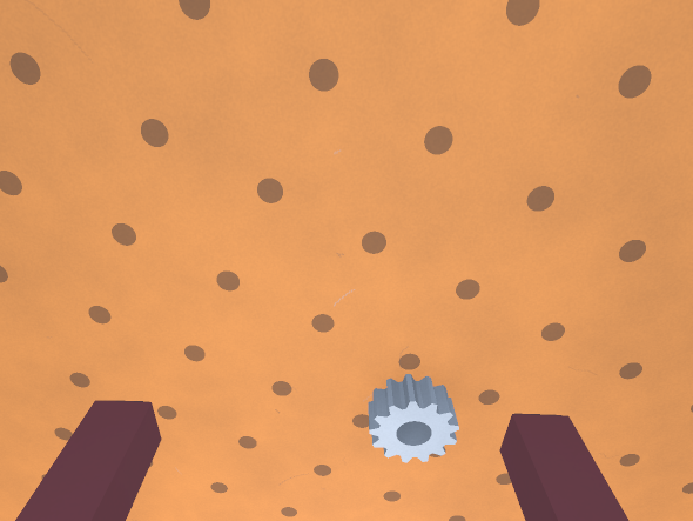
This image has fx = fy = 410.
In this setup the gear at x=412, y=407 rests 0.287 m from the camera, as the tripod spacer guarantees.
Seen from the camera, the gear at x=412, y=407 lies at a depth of 0.287 m.
